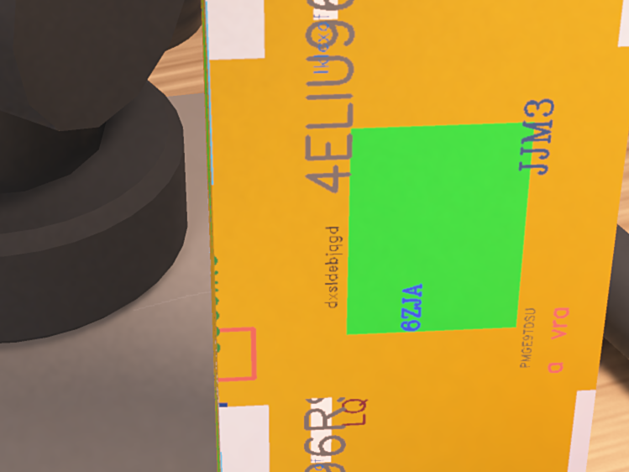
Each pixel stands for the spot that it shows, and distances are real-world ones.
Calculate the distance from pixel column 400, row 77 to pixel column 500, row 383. around 7 cm
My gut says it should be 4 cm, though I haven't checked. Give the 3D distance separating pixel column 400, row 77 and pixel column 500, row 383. around 7 cm
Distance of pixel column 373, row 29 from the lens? around 31 cm
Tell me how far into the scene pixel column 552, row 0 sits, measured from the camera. around 30 cm
